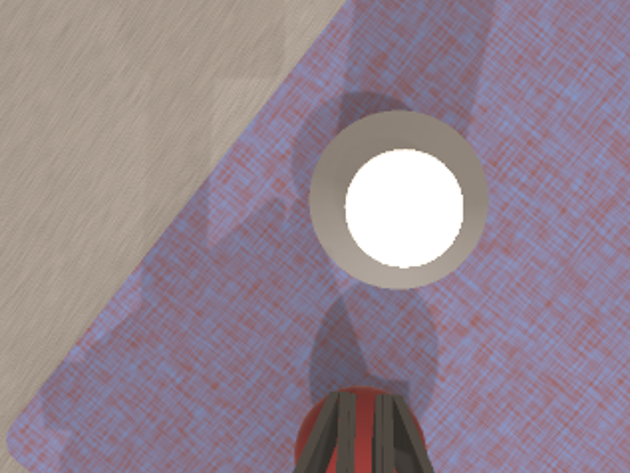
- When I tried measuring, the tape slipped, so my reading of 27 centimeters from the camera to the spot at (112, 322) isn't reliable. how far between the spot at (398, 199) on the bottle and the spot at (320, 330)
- approximately 18 centimeters
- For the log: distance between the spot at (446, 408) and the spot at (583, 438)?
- approximately 6 centimeters
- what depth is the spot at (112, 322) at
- approximately 37 centimeters
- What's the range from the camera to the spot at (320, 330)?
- approximately 36 centimeters
